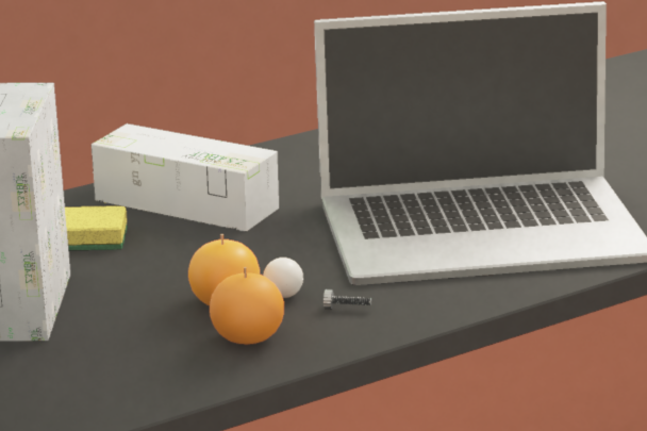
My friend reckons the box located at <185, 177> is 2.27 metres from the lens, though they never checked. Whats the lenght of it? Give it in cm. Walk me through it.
Depth ≈ 212.4 cm
Opposite edges: (93, 160), (278, 194)
Apparent span = sqrt((278 - 93)^2 + (194 - 160)^2) = 188 px
Focal length ≈ 1930 px
Physical span = depth * apparent span / focal length = 212.4 * 188 / 1930 = 20.7 cm
